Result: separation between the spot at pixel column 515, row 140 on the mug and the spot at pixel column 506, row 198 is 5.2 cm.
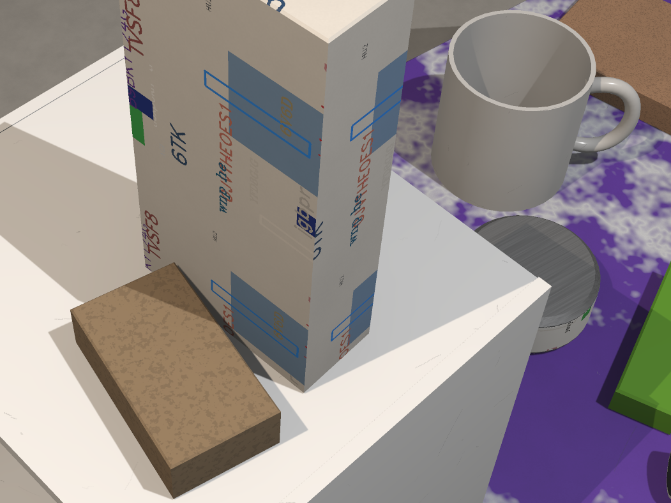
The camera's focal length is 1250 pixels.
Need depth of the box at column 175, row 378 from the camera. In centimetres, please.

~43.8 cm

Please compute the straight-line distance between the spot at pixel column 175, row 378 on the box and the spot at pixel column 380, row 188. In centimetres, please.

~10 cm

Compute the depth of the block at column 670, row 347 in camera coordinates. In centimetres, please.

~71.1 cm

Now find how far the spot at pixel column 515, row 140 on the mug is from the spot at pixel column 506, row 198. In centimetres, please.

5.2 cm

